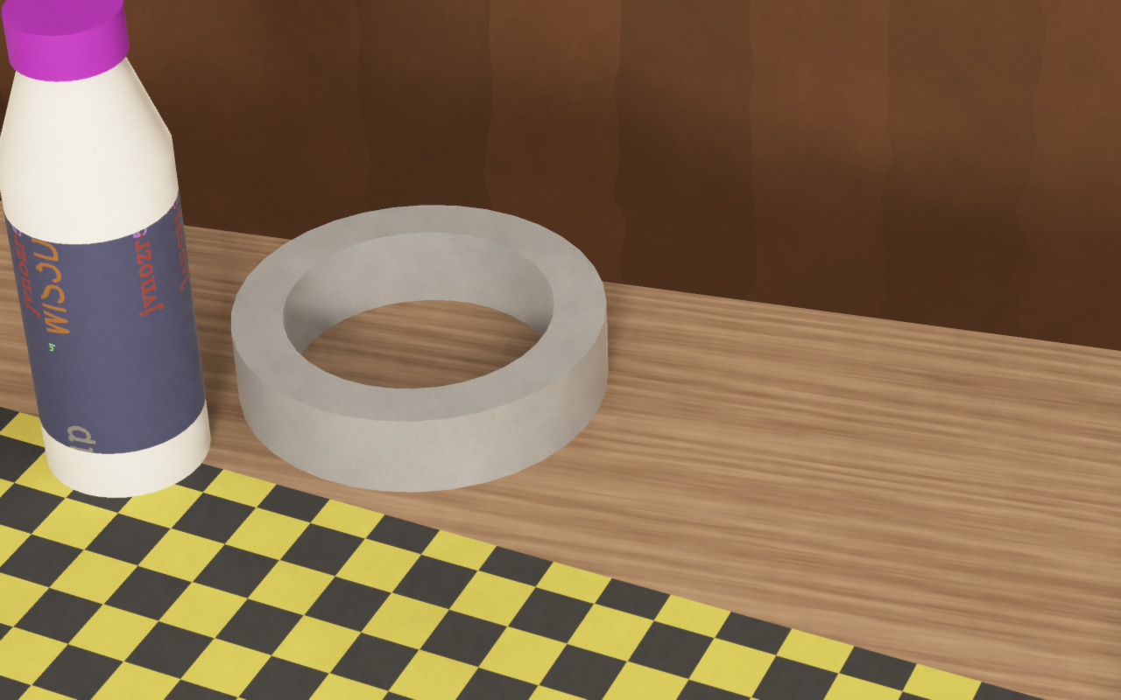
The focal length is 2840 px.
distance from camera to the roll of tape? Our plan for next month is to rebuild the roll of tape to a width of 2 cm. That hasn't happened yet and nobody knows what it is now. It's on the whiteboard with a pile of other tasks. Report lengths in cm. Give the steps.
Actual size ≈ 10.3 cm
Opposite edges: (234, 364), (607, 333)
Size in pixels = √((607 - 234)² + (364 - 333)²) = 374 px
Depth = focal length · actual size / size in pixels = 2840 · 10.3 / 374 = 78.2 cm
